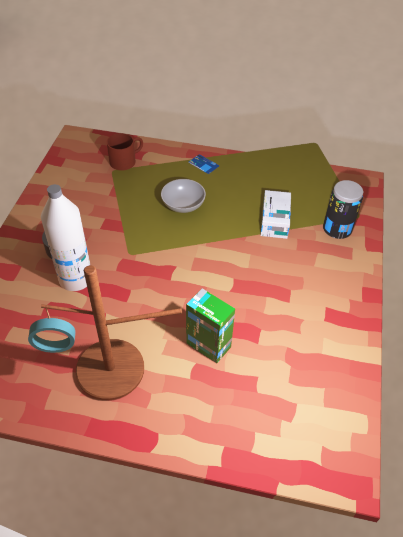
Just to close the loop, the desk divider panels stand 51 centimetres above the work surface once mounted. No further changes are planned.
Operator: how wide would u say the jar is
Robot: 8 centimetres
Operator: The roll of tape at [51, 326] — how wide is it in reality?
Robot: 9 centimetres
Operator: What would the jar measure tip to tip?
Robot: 16 centimetres
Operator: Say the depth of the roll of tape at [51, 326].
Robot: 112 centimetres
